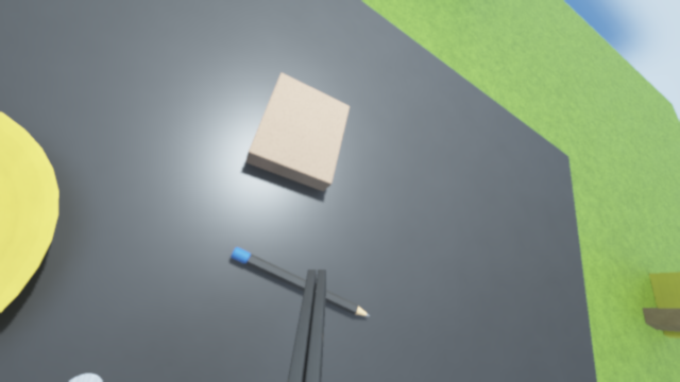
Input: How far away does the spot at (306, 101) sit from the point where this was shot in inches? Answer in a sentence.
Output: It's roughly 11.7 in from the lens.
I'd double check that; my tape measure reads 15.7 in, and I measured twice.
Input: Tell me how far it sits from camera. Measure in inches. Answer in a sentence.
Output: The stated value is 15.7 in.
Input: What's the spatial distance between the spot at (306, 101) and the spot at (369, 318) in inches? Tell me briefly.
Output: 12.6 in
